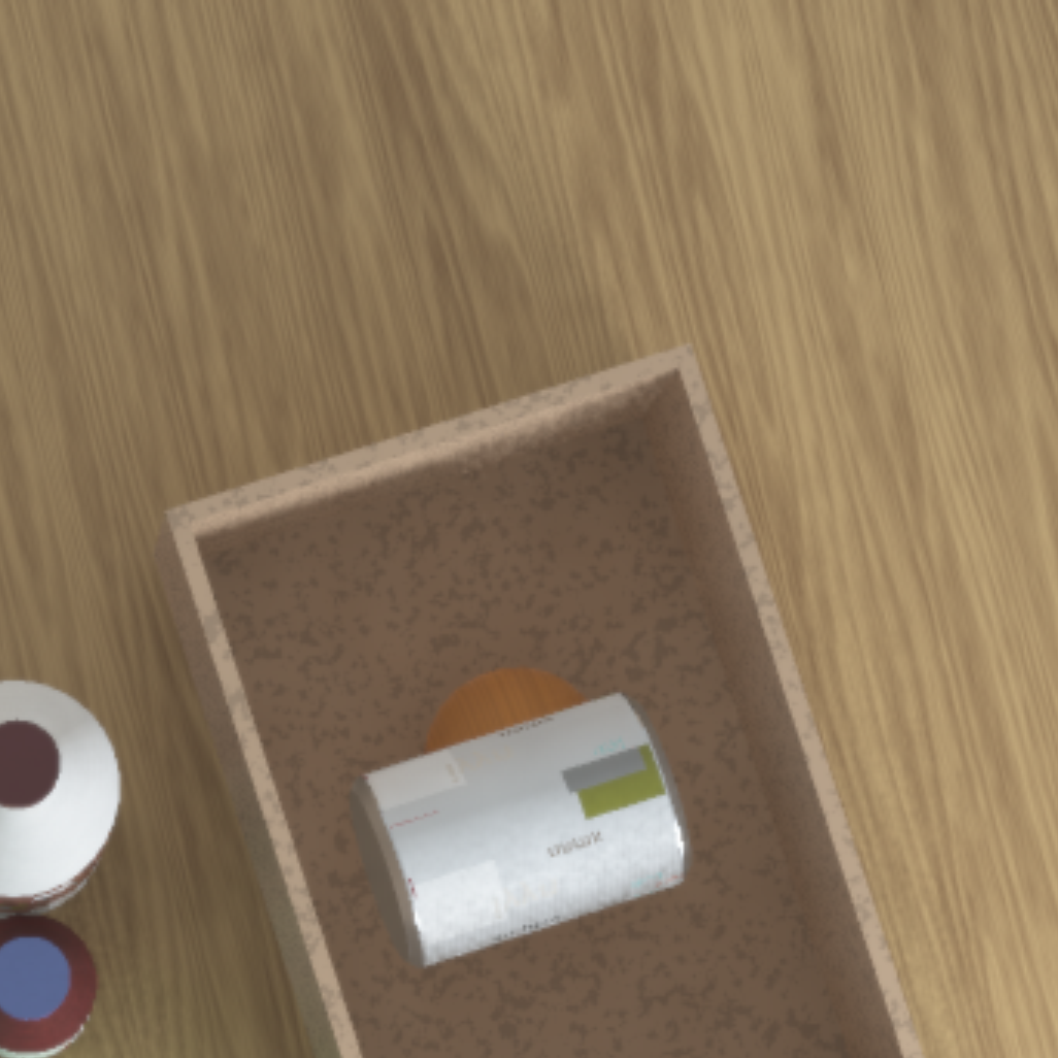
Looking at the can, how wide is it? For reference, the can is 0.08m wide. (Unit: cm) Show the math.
True span = 8.0 cm (given)
So the width is 8.0 cm.
